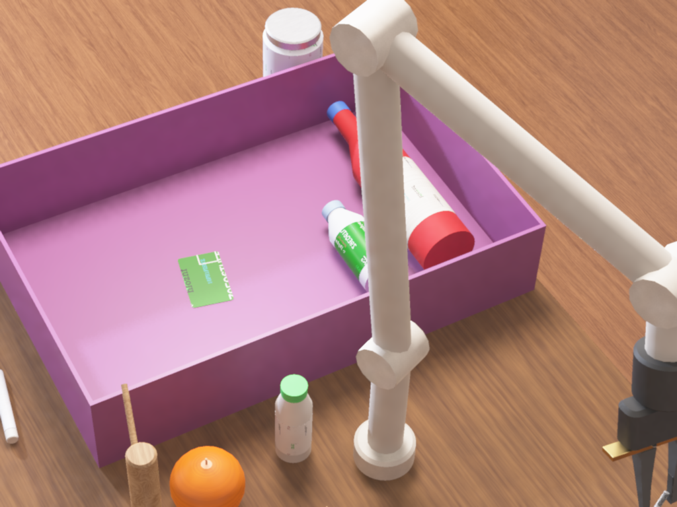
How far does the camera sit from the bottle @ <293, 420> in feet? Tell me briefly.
The depth is 5.8 feet.

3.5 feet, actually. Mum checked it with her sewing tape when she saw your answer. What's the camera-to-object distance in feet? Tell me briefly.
According to the information above, 3.5 feet.

